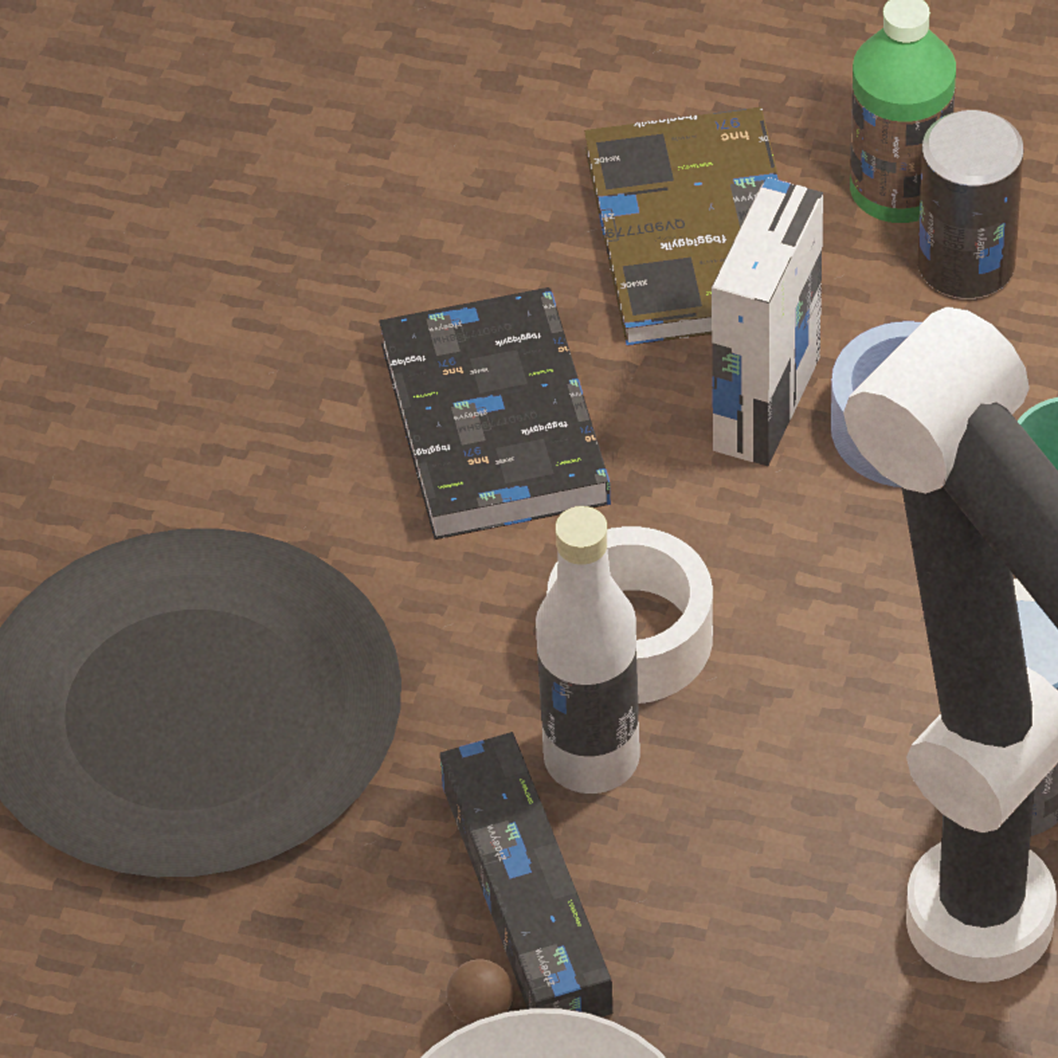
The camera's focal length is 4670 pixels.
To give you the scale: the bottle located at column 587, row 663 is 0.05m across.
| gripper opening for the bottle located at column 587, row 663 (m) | 0.05 |
